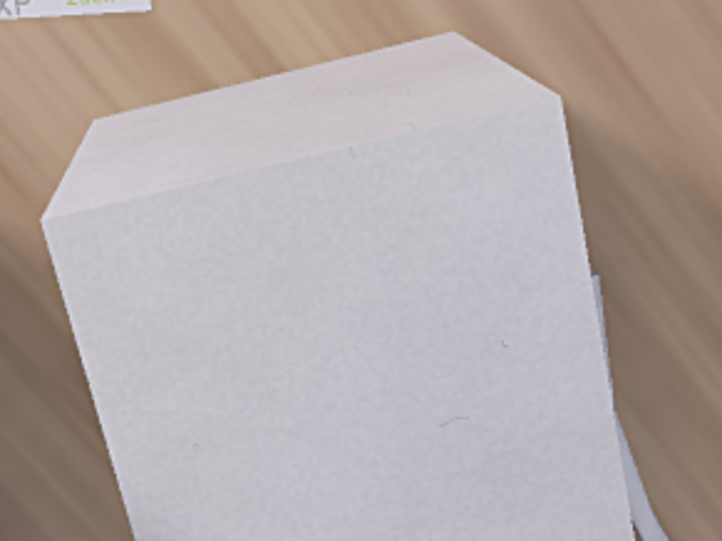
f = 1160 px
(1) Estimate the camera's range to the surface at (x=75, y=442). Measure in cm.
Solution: 18.4 cm.
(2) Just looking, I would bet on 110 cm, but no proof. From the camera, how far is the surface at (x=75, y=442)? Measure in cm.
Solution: 18.4 cm.
